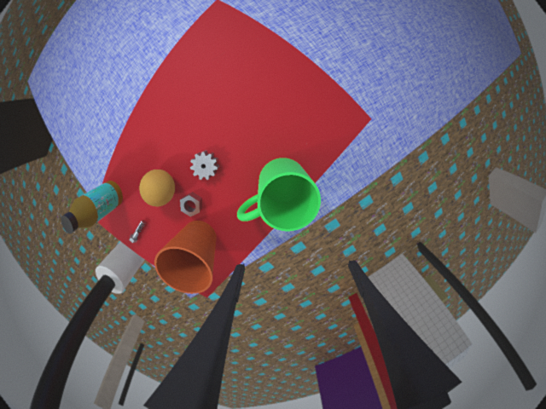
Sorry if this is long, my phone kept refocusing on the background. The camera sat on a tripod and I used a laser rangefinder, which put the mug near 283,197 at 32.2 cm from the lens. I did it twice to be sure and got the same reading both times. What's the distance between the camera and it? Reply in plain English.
Measured from the camera, the mug near 283,197 is 32.2 cm away.
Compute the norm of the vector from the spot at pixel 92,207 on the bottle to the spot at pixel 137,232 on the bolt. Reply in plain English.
The 3D distance between the spot at pixel 92,207 on the bottle and the spot at pixel 137,232 on the bolt comes to 11 cm.
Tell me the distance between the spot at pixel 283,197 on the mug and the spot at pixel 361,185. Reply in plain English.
The distance from the spot at pixel 283,197 on the mug to the spot at pixel 361,185 is 13.3 cm.
